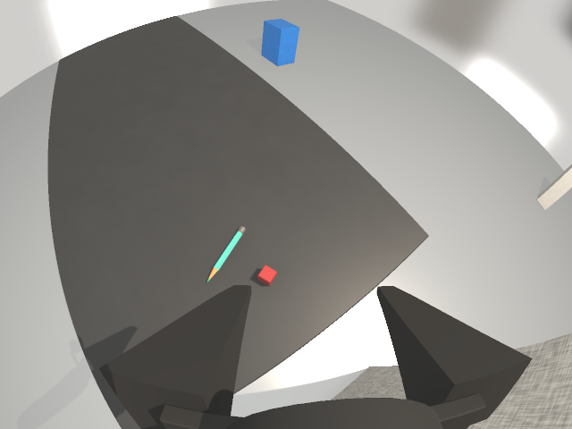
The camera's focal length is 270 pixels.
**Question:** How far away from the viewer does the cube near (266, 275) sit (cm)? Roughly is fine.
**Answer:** 37

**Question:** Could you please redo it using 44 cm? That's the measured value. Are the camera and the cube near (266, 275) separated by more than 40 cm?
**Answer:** Yes

